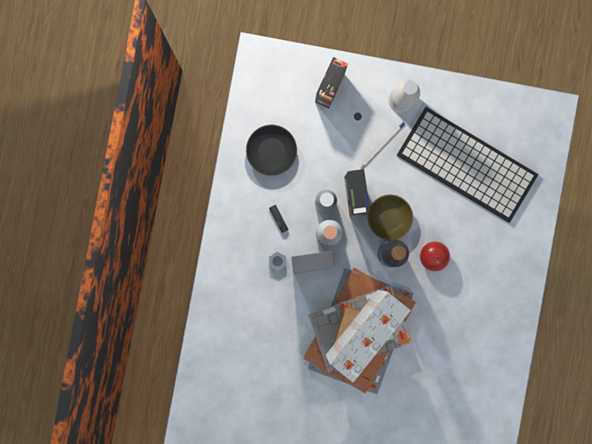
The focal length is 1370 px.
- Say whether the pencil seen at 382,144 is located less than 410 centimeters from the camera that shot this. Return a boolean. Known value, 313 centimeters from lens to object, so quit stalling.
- true
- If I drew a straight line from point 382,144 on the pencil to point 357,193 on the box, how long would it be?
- Going straight from point 382,144 on the pencil to point 357,193 on the box covers 23 centimeters.
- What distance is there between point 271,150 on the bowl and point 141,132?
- Straight-line distance, point 271,150 on the bowl to point 141,132: 40 centimeters.
